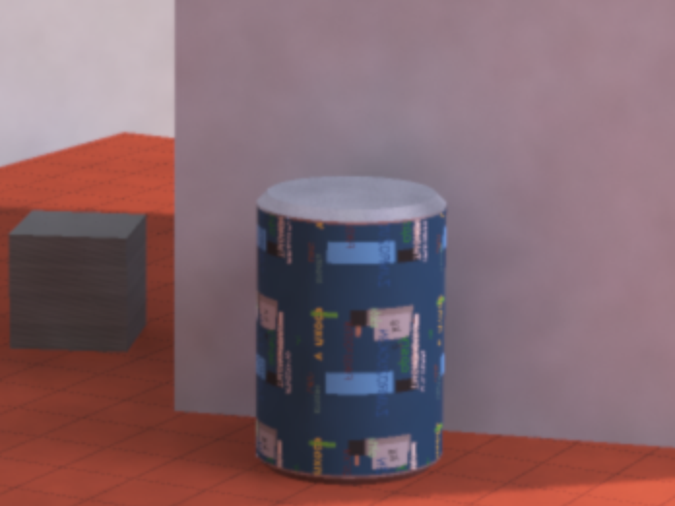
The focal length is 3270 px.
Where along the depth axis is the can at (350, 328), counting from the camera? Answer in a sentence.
Its depth is about 1.26 m.
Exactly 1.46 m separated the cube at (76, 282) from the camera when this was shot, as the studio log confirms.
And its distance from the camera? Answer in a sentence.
The depth is 1.46 m.
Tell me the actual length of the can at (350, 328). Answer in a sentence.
It's 0.12 m long.
